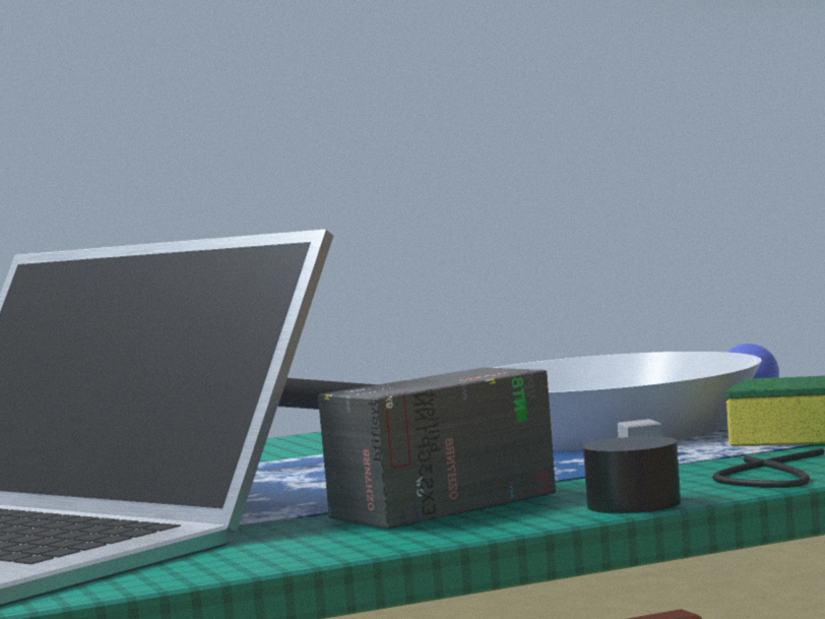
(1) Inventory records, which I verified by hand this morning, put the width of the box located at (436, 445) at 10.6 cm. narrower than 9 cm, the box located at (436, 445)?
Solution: No.
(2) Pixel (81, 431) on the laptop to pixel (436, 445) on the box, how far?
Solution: It comes to 31.2 cm.
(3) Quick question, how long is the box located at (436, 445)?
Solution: 17.6 cm.
